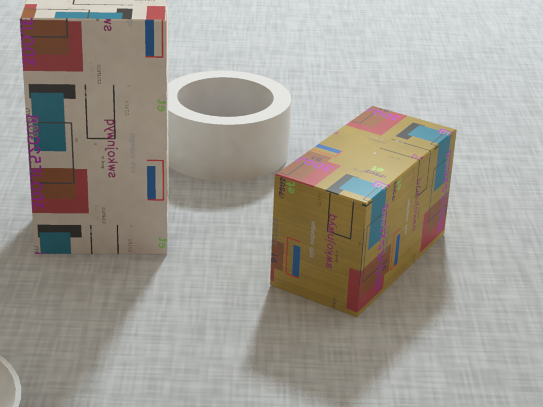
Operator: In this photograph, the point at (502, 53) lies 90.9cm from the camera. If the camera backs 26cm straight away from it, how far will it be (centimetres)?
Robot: 116.9cm
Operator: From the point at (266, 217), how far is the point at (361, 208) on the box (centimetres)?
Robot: approximately 11.9cm
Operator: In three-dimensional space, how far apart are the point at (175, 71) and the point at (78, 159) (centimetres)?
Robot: approximately 25.4cm
